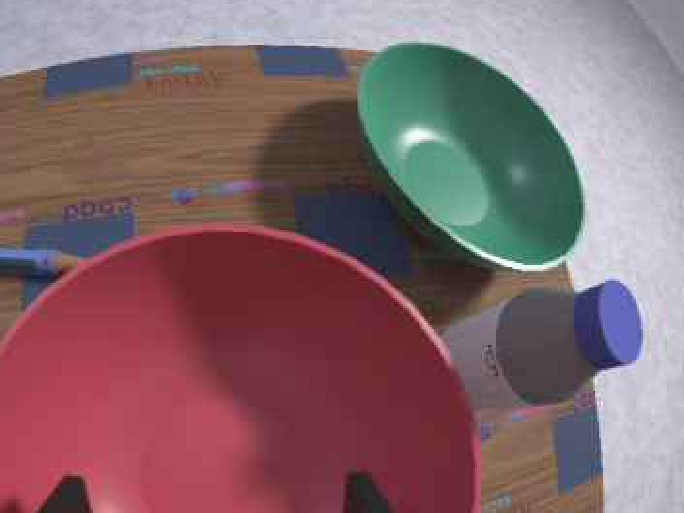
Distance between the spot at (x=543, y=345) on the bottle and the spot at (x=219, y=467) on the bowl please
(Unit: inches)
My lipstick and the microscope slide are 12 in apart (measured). 5.9
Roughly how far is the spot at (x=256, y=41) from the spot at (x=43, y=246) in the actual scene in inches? 47.7
